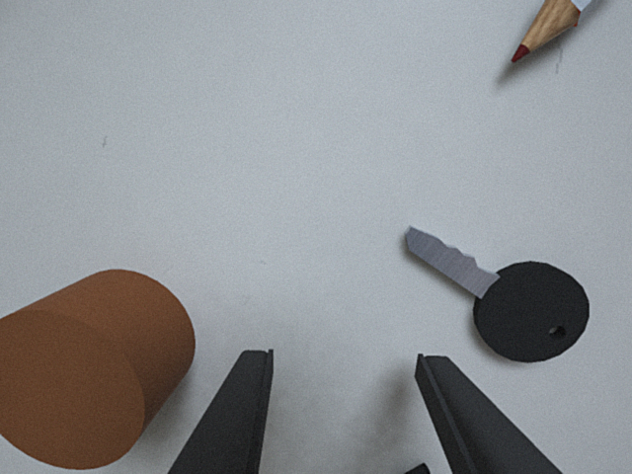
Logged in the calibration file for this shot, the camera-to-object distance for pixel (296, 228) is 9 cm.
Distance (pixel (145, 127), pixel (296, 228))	4 cm
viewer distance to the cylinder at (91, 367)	7 cm
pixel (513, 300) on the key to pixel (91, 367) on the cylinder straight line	9 cm
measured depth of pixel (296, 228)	9 cm
